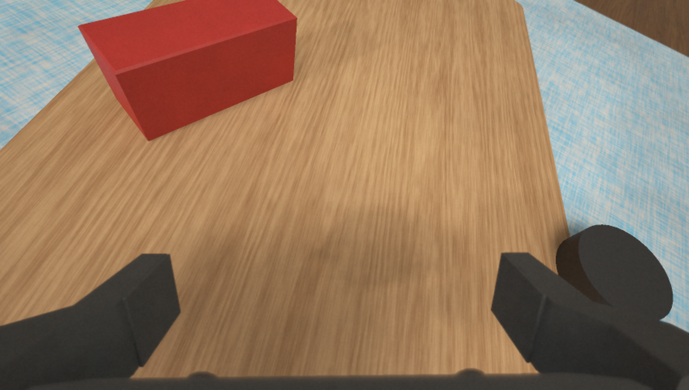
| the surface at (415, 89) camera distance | 0.223 meters. |
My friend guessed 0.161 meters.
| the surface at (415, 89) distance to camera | 0.223 meters. |
